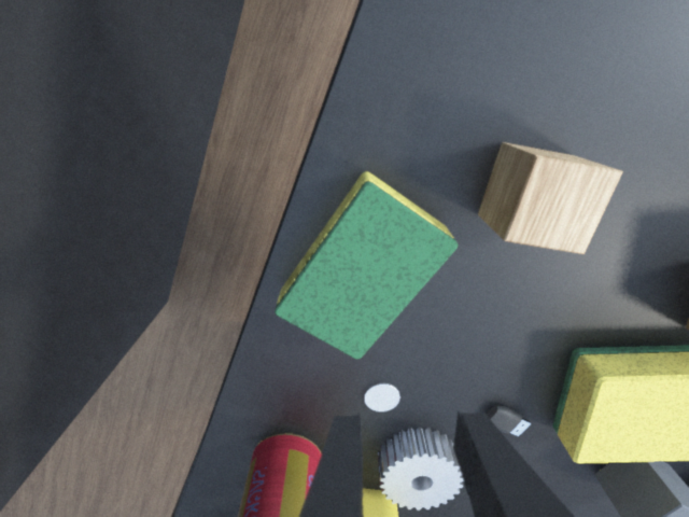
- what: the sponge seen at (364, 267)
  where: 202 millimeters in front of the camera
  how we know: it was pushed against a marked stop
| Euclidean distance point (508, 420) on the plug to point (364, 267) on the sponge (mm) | 168 |
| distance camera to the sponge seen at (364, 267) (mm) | 202 |
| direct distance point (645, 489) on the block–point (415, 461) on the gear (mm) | 165 |
